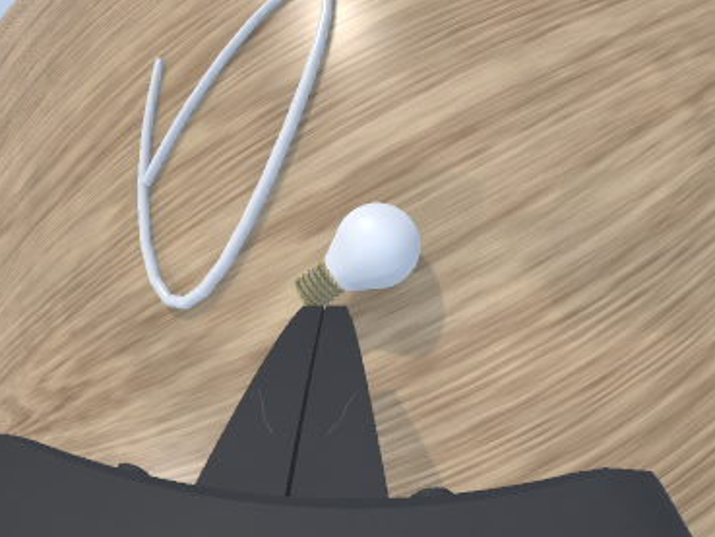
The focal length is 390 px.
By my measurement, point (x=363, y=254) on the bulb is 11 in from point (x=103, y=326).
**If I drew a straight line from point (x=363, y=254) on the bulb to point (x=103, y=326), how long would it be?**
11 in

